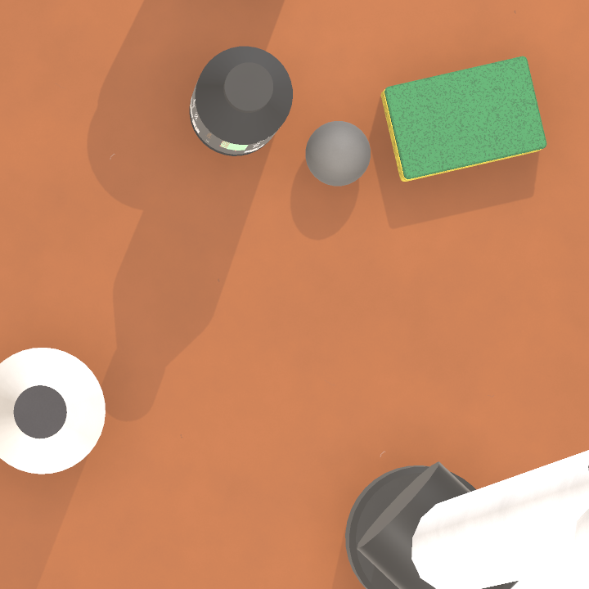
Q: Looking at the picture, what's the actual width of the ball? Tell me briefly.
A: The span of the ball from edge to edge is 4 centimeters.
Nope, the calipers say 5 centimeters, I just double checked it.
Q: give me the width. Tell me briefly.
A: The true width of the ball is 5 centimeters.
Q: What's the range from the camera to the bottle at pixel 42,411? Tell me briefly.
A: The bottle at pixel 42,411 sits 198 centimeters from the camera.
